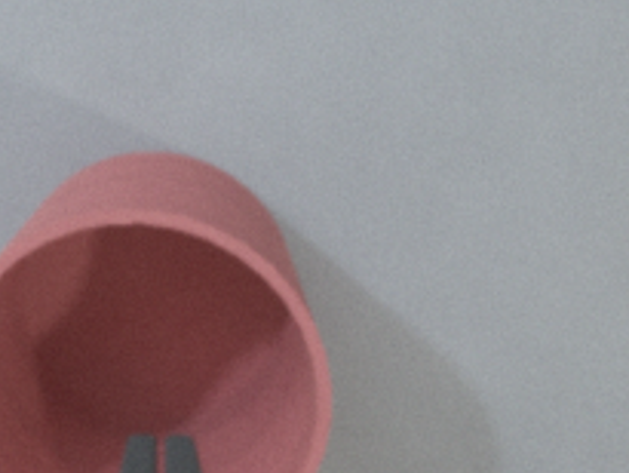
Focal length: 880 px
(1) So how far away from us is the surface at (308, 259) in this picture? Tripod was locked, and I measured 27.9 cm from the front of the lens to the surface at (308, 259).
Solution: 27.9 cm.
